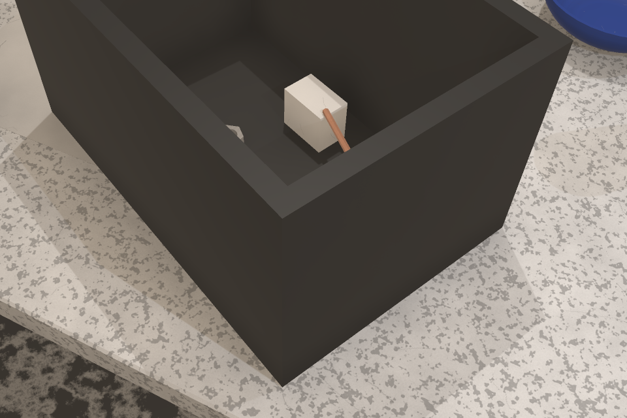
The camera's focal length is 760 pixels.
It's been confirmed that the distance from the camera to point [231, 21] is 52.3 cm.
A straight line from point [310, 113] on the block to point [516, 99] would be 14.9 cm long.
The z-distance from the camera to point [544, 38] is 33.2 cm.
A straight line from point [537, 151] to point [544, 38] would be 15.6 cm long.
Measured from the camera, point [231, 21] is 52.3 cm away.
